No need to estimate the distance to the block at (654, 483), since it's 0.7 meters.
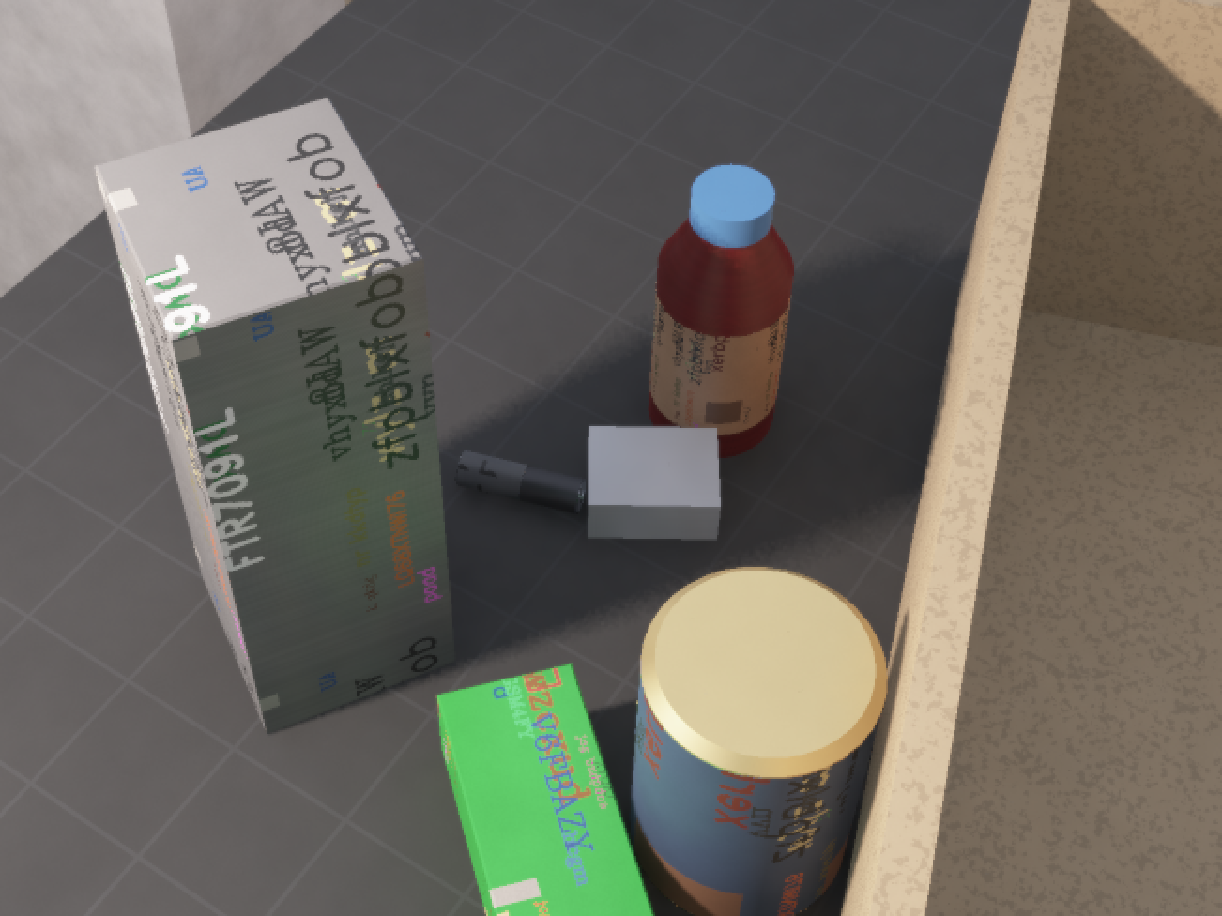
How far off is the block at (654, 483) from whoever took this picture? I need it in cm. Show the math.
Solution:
Distance from the camera ≈ 70.0 cm, as given
There's nothing to calculate: the depth is 70.0 cm.
